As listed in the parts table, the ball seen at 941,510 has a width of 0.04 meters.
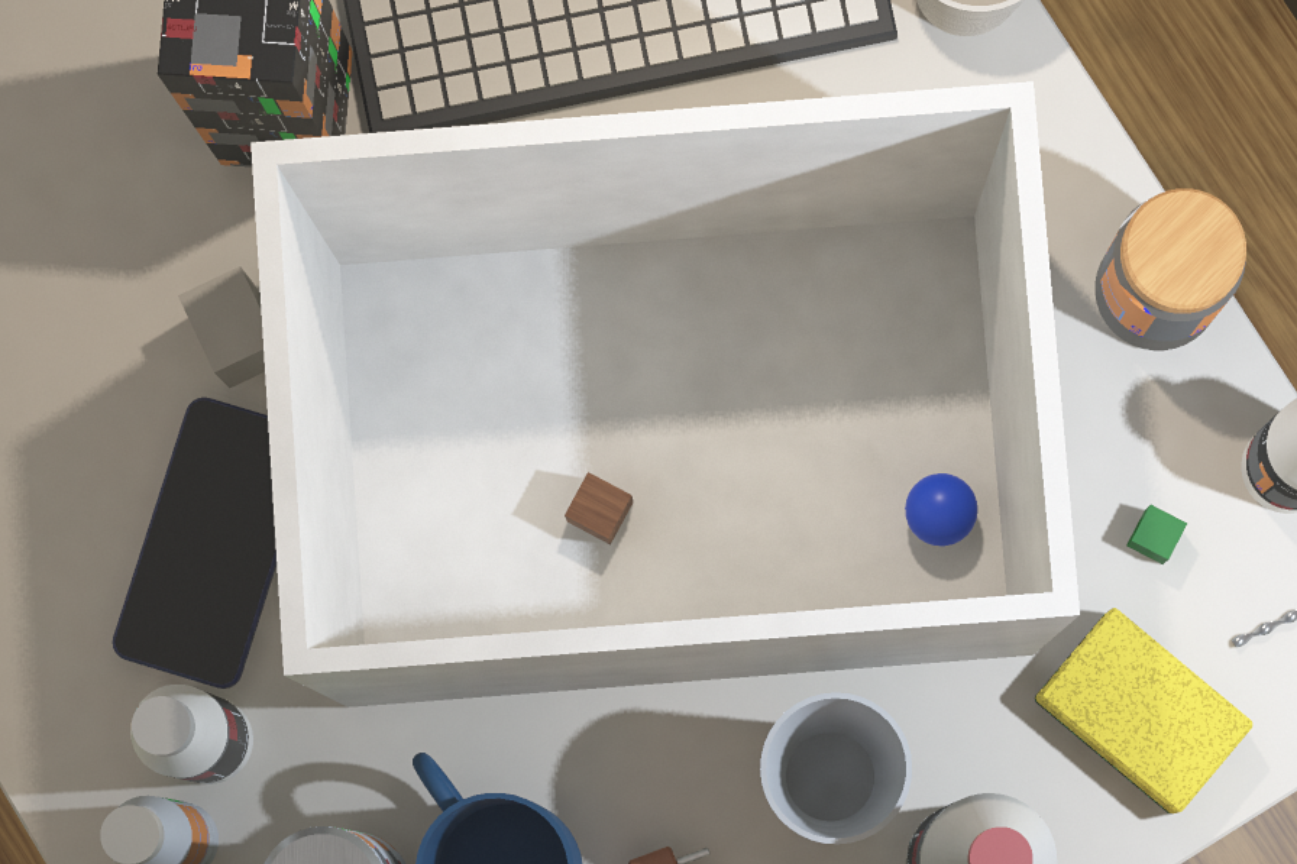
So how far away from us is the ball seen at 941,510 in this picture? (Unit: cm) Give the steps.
Real span ≈ 4.0 cm (given)
Edge pixels: (905, 509), (977, 509)
Span in the image = 977 − 905 = 72 px
Focal length ≈ 2830 px
Depth = focal length × real span ÷ span in the image = 2830 × 4.0 ÷ 72 = 157.2 cm
